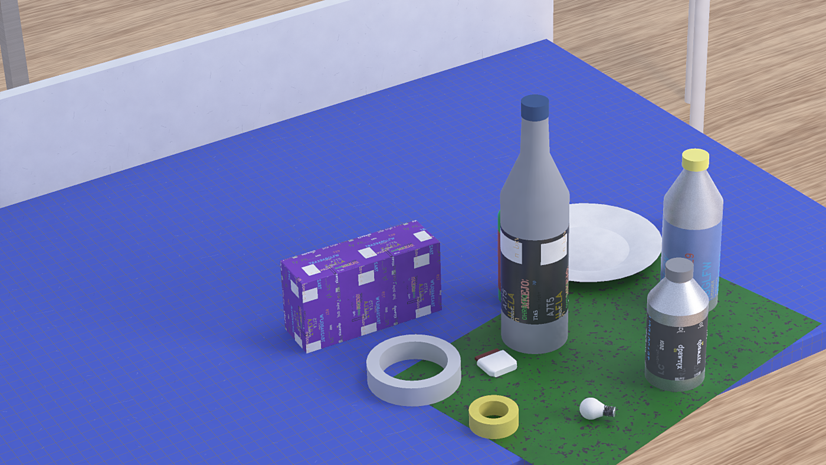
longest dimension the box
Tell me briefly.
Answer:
The longest visible dimension of the box is 0.19m.
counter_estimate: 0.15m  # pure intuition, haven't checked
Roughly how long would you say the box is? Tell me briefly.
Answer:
The span of the box along its longest direction is 0.19m.
